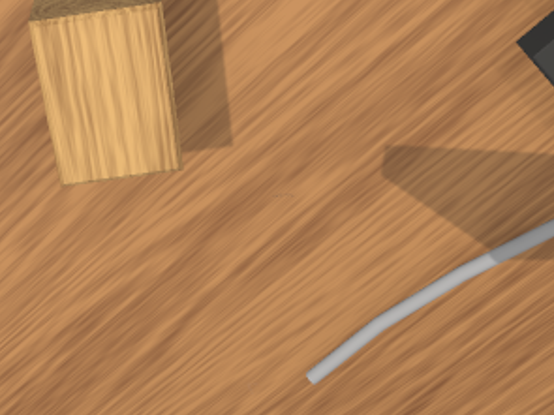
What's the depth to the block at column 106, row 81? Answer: about 30 cm
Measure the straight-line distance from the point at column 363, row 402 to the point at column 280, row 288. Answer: about 6.1 cm
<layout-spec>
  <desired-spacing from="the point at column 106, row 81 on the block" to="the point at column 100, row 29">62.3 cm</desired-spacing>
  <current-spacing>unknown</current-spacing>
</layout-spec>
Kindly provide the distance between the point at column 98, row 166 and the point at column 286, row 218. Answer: about 7.8 cm
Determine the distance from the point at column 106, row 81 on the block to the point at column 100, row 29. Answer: about 1.5 cm
